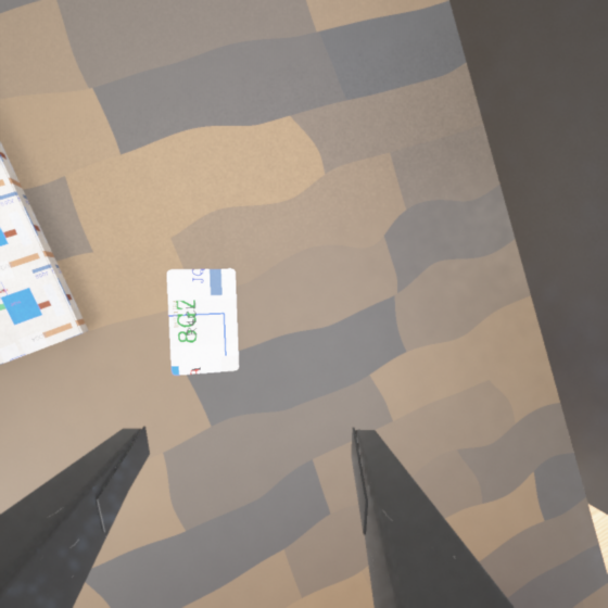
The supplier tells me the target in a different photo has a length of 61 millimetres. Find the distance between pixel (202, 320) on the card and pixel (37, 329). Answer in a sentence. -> I get 116 millimetres.
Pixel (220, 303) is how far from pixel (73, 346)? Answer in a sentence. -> That's roughly 116 millimetres.
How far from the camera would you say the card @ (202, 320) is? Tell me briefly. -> Approximately 310 millimetres.
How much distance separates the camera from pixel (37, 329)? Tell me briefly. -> About 271 millimetres from the camera.
